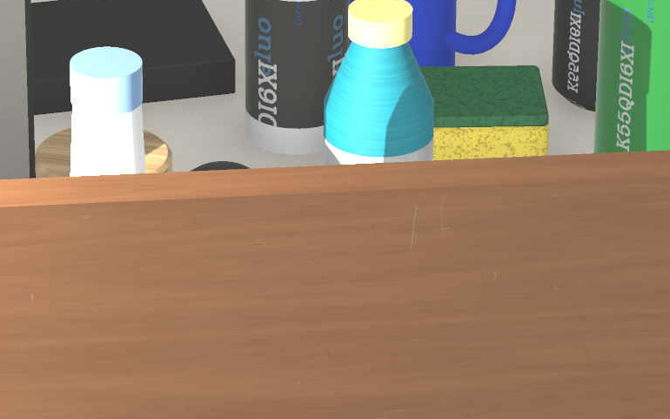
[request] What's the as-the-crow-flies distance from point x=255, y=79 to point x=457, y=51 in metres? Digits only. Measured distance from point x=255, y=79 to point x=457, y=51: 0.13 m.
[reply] 0.13
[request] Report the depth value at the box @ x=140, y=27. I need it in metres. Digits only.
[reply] 2.31
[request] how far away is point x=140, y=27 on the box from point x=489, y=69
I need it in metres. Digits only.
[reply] 0.21
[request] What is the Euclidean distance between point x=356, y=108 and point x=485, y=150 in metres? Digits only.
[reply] 0.19
